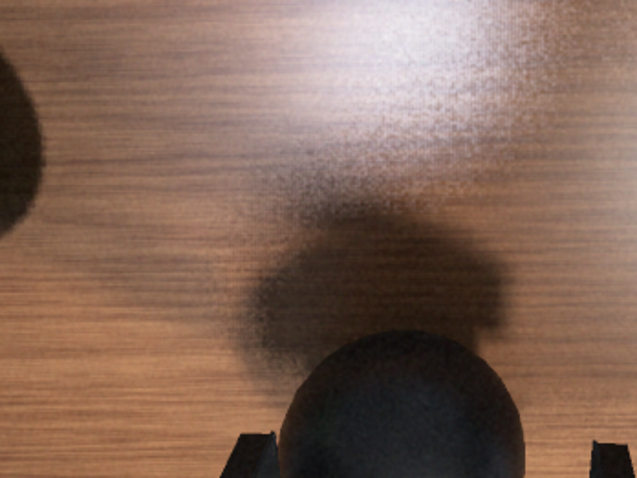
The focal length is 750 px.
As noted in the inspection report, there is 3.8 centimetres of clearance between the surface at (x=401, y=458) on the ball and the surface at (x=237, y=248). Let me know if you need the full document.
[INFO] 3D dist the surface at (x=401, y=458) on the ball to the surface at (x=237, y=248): 3.8 centimetres
